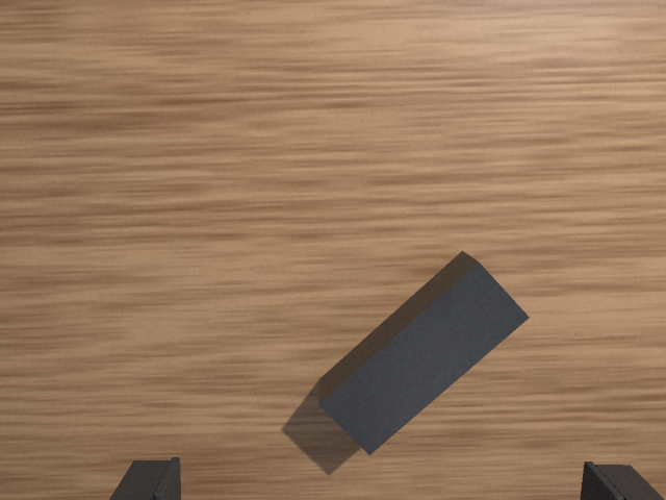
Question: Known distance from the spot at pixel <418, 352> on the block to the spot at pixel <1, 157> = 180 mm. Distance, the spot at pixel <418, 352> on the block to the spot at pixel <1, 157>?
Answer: 180 mm

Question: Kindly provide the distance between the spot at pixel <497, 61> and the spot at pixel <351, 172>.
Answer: approx. 70 mm

